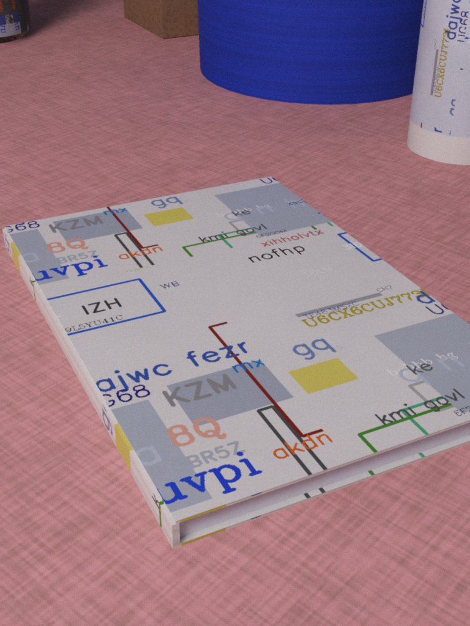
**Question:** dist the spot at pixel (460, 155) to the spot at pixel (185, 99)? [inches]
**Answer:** 7.2

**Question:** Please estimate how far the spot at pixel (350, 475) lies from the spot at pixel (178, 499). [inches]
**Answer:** 2

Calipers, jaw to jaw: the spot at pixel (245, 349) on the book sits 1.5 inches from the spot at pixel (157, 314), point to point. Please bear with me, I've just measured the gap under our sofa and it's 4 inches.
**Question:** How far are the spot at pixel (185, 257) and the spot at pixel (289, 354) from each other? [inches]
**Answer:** 3.1

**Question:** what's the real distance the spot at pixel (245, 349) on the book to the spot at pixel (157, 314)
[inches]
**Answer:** 1.5

